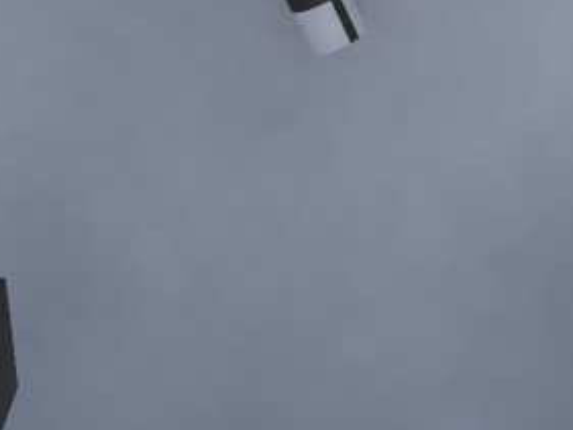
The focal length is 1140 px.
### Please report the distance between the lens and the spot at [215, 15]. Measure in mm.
~393mm

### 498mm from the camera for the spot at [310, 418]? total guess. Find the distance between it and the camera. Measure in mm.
~461mm

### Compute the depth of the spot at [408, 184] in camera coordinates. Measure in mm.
~422mm

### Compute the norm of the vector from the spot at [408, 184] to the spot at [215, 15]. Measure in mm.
~95mm

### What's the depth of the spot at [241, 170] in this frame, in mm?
~417mm

